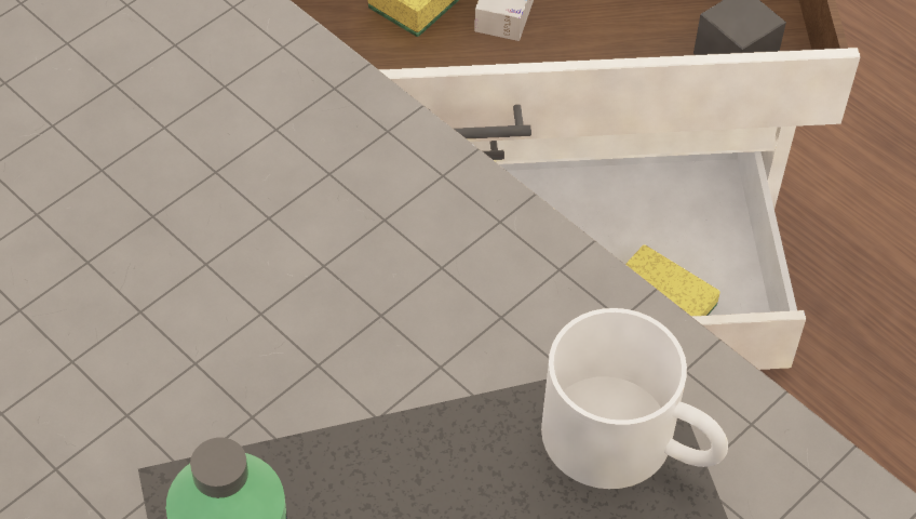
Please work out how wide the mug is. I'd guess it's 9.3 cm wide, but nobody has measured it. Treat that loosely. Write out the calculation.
Depth ≈ 110.9 cm
Edges: (542, 416), (685, 379)
Size in the image = √((685 − 542)² + (416 − 379)²) = 148 px
Focal length ≈ 1820 px
Real size = depth × size in the image / focal length = 110.9 × 148 / 1820 = 9.0 cm
